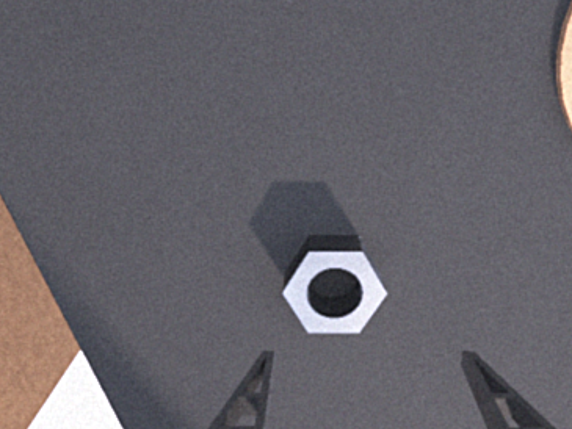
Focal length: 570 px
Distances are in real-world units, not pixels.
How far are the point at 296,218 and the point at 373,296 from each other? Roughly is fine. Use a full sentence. The direct distance between the point at 296,218 and the point at 373,296 works out to 4 cm.
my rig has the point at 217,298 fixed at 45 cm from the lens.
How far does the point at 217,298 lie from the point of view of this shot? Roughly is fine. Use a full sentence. The point at 217,298 has a depth from the camera of 45 cm.
